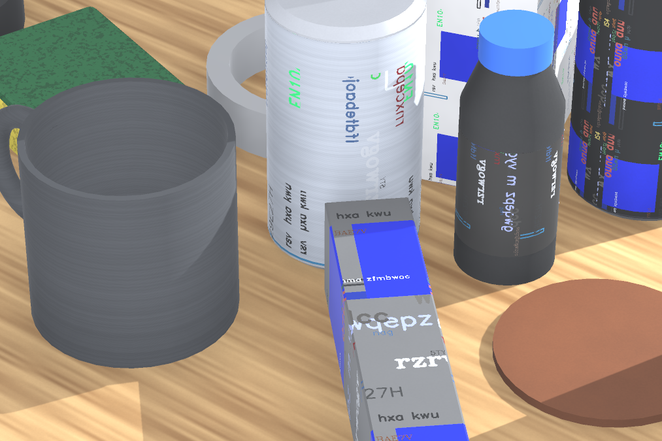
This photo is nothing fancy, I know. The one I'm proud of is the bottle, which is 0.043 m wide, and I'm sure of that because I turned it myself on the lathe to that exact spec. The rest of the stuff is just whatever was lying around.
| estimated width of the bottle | 0.043 m |
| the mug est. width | 0.09 m |
